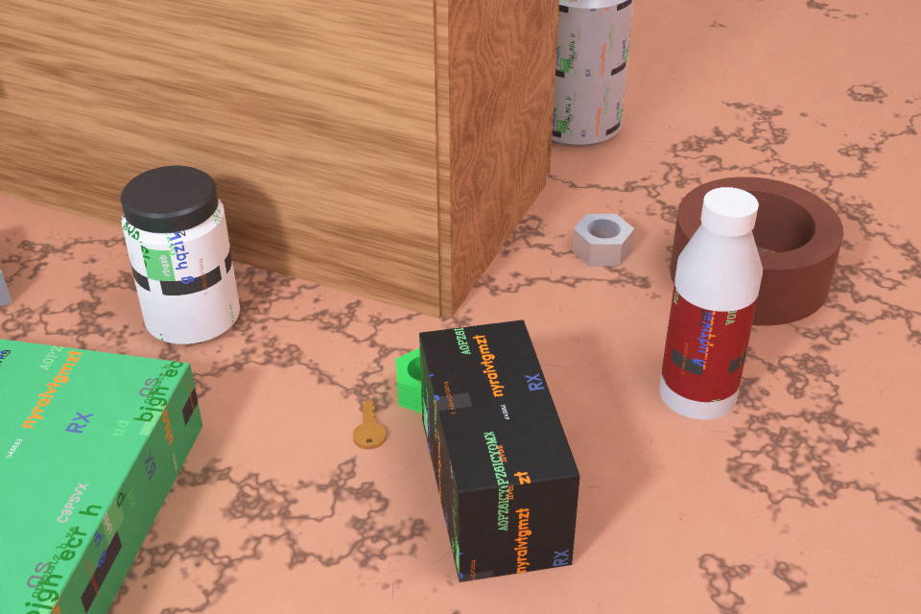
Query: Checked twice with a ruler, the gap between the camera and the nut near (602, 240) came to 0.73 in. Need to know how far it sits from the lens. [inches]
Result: About 32.5 in, going by the photo. Is 0.73 in a typo?
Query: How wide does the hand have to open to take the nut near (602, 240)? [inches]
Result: about 1.7 in
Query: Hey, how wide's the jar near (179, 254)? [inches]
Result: about 2.5 in
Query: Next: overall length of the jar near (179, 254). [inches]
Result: about 4.7 in
